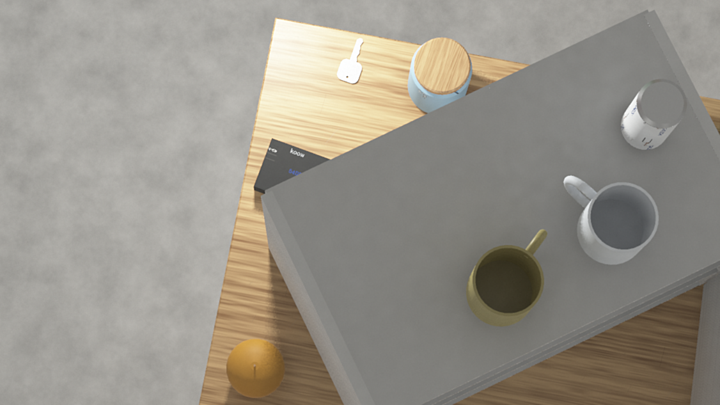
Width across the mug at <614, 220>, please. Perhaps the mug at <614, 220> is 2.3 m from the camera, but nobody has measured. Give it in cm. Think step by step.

Depth ≈ 243.2 cm
Endpoints: (577, 224), (655, 204)
Size in the image = √((655 - 577)² + (224 - 204)²) = 81 px
Focal length ≈ 2280 px
Real size = depth × size in the image / focal length = 243.2 × 81 / 2280 = 8.6 cm
